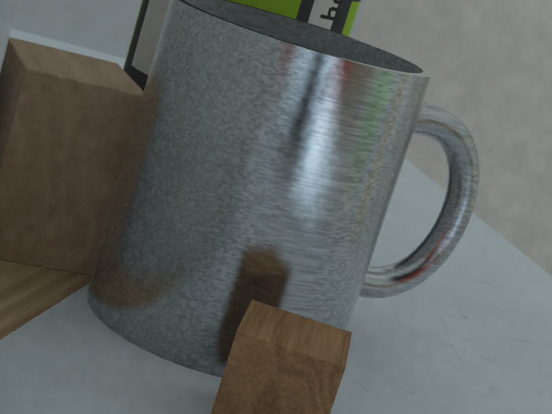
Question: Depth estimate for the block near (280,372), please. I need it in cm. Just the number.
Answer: 29.2

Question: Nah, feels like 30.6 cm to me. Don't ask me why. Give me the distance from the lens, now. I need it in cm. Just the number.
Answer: 29.2

